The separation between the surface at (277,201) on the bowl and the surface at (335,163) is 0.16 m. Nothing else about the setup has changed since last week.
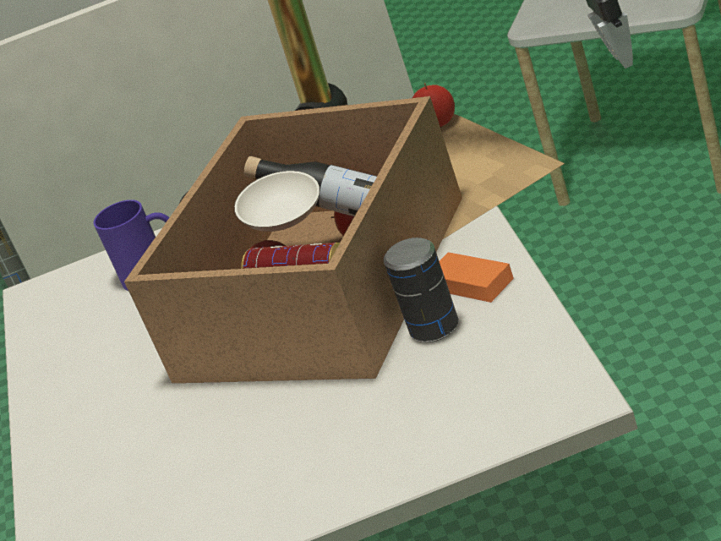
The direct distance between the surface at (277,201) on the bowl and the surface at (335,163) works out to 0.16 m.
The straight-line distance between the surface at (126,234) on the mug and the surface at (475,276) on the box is 0.53 m.
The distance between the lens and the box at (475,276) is 1.99 m.
